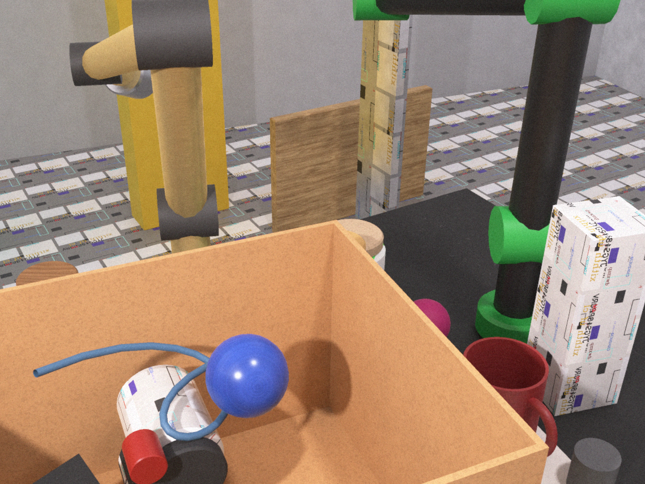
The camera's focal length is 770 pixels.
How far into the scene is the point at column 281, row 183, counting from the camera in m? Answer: 2.595 meters
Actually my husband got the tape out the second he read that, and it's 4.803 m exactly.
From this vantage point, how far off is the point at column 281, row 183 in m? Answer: 4.803 meters
